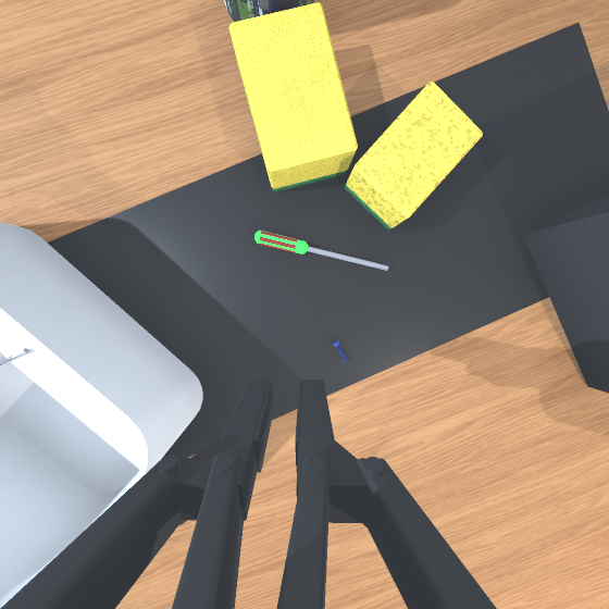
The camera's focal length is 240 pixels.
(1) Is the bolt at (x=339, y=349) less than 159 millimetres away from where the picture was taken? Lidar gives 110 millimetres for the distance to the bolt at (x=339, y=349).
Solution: Yes
